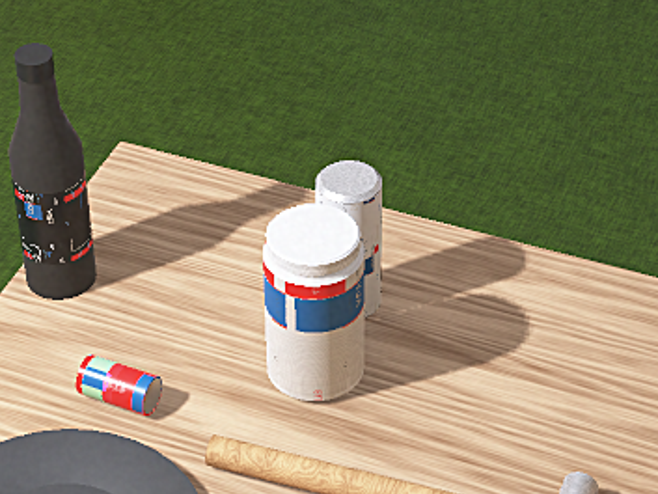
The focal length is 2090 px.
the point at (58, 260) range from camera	173 cm
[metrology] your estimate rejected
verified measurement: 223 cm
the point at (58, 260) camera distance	223 cm
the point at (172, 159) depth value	245 cm
